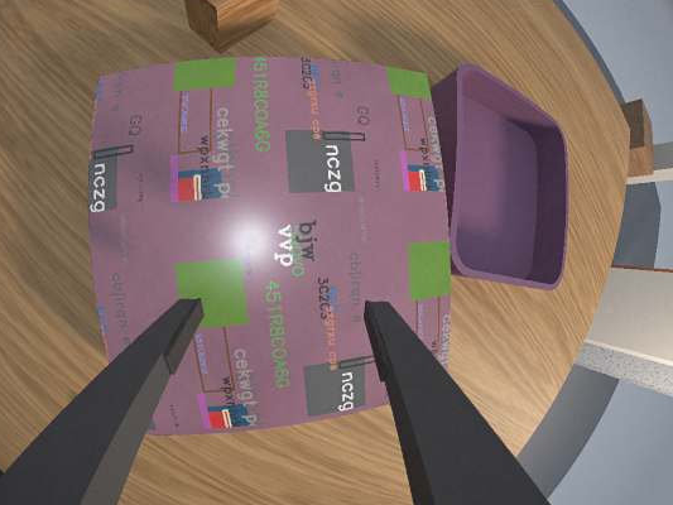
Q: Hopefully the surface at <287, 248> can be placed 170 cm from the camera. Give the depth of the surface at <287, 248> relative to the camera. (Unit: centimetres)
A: 13
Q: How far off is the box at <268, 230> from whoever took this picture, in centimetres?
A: 13
